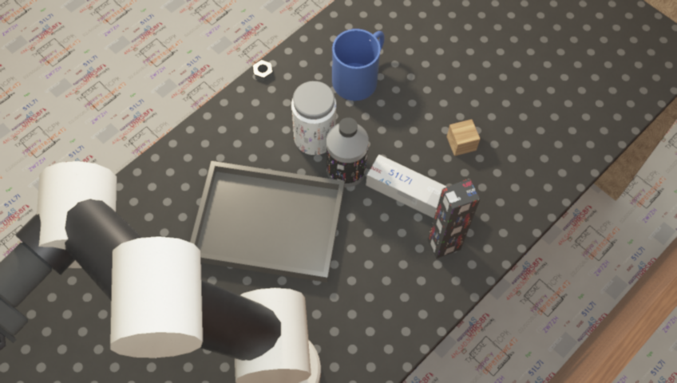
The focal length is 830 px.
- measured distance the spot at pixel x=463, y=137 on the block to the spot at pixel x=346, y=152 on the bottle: 9.1 inches
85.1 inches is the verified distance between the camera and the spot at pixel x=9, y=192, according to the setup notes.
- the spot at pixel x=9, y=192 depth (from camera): 85.1 inches
